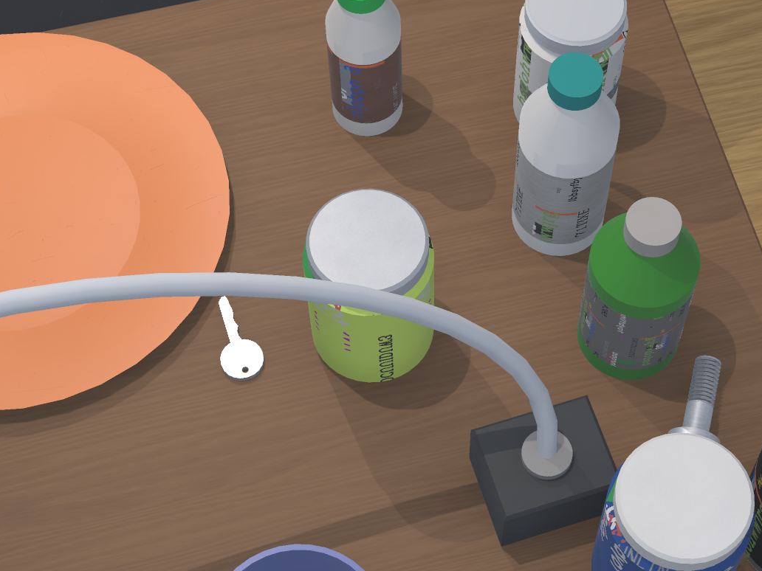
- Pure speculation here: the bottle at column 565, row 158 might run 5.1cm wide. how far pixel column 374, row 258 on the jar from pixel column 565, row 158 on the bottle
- 12.5cm.
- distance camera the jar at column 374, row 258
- 95.1cm.
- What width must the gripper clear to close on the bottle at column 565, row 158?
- 5.6cm.
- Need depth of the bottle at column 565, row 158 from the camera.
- 98.5cm.
